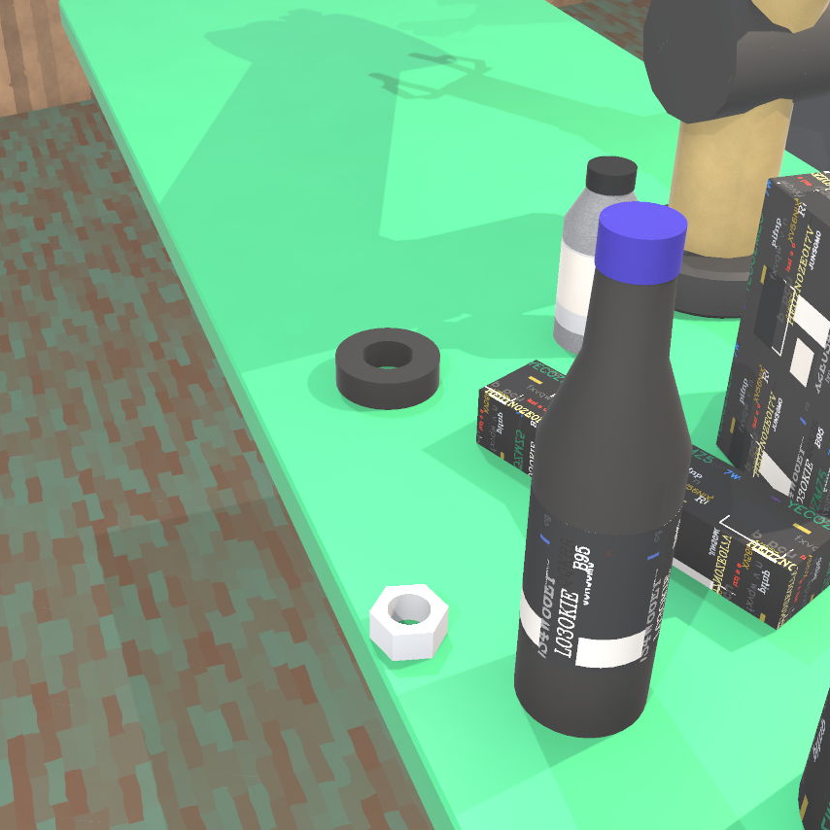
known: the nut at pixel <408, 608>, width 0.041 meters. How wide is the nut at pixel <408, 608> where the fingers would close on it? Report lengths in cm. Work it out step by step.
Physical size ≈ 4.1 cm (as stated)
Answer: 4.1 cm
